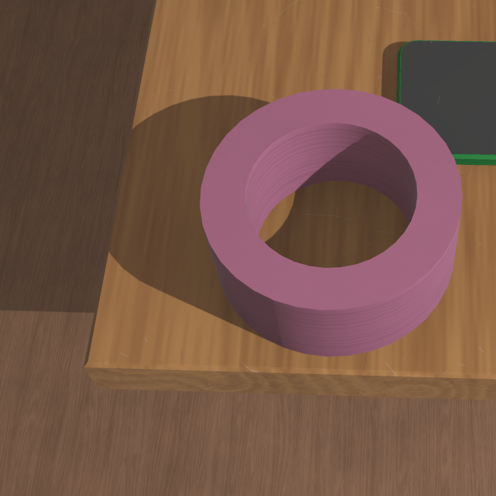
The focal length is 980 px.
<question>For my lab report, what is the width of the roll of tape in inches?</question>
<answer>Looks like 4.5 inches.</answer>
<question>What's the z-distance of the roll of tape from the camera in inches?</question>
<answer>Approximately 18.6 inches.</answer>
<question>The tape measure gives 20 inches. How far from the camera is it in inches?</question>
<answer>The camera is 20 inches from the roll of tape.</answer>
